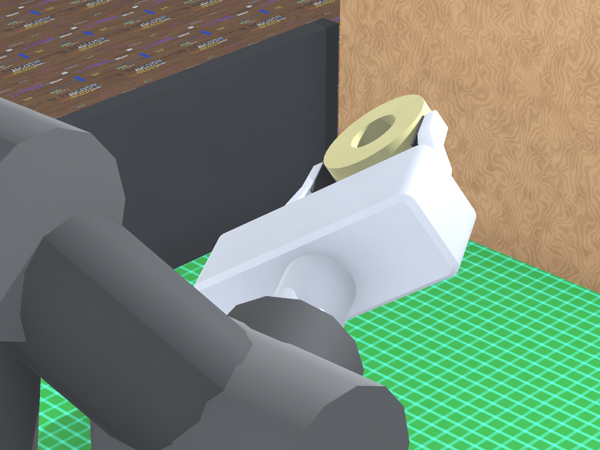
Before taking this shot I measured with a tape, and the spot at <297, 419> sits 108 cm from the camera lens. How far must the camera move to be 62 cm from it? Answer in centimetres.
46 cm

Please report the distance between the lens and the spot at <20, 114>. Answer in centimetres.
about 109 cm

